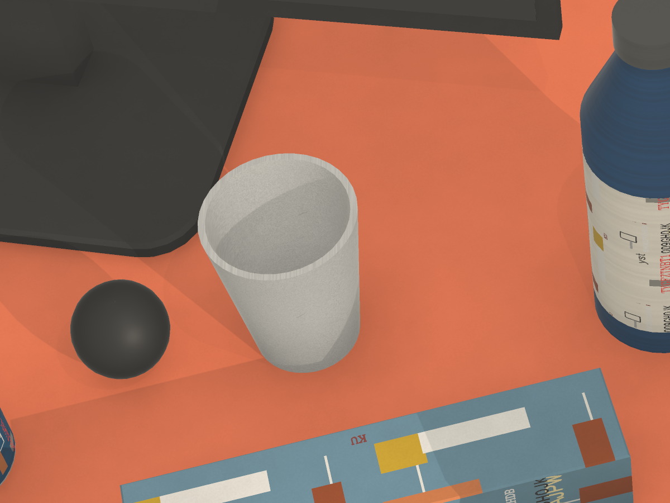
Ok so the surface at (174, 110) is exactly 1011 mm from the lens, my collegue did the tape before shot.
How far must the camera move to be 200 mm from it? 811 mm.
